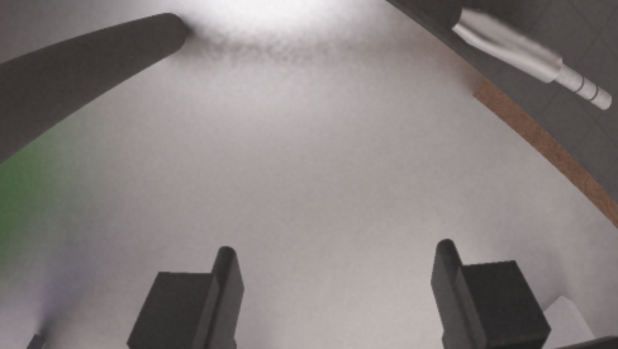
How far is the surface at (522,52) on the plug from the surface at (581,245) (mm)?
Straight line: 1198 mm.
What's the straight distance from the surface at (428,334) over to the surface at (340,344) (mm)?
Estimated: 287 mm.
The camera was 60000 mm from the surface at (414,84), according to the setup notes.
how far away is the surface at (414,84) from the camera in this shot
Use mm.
I think there's been a mix-up: it looks like 786 mm, not 60000 mm.
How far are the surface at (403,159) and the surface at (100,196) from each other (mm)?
~767 mm
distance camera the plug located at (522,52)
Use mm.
Around 99 mm.
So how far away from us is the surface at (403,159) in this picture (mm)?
About 866 mm from the camera.
